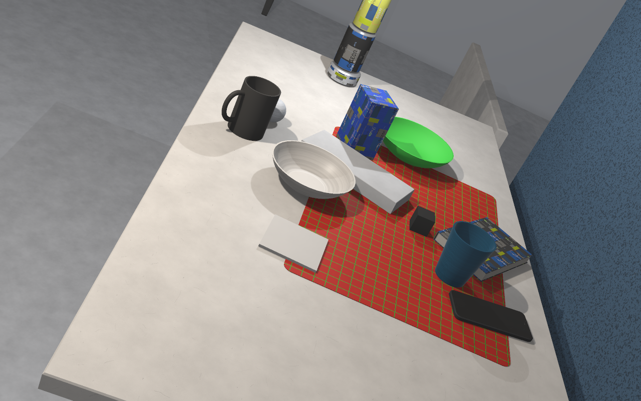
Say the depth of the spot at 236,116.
1.49m
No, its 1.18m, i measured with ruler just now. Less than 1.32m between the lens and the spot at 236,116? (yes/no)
yes
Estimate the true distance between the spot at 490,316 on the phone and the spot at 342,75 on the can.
0.66m
